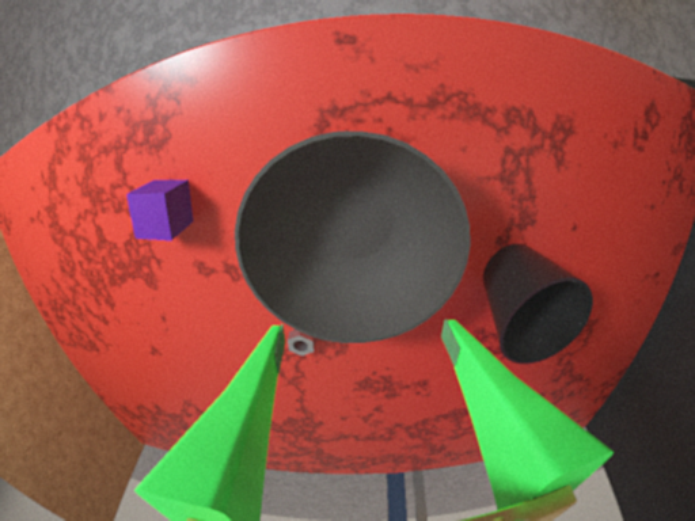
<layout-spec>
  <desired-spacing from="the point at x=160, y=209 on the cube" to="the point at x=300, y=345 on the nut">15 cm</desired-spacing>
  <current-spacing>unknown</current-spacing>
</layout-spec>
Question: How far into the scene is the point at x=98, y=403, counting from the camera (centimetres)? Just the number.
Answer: 44.1

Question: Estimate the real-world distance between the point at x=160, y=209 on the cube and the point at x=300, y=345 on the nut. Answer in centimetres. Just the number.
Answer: 19.3

